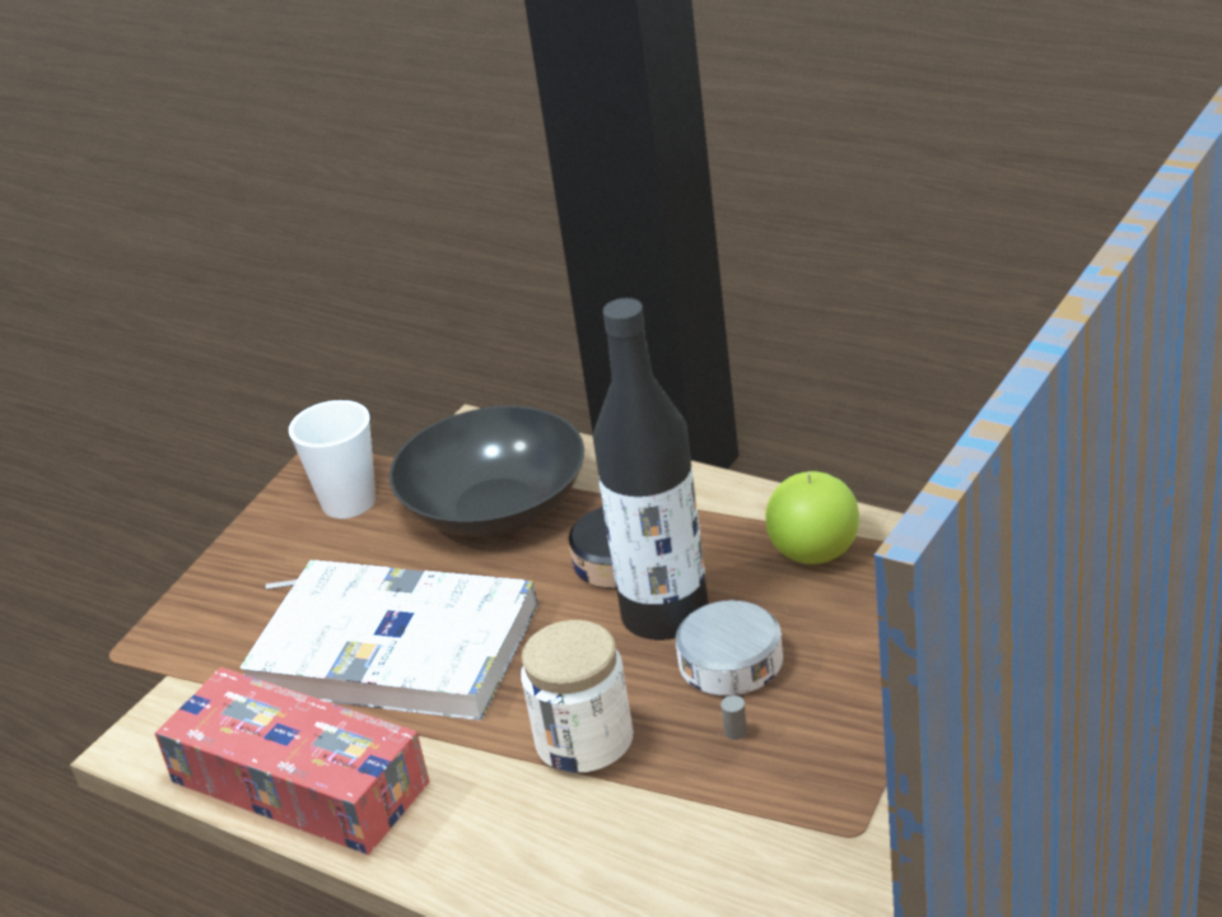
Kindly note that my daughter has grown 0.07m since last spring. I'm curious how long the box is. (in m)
~0.21m

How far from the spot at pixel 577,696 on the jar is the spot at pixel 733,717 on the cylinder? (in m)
~0.13m

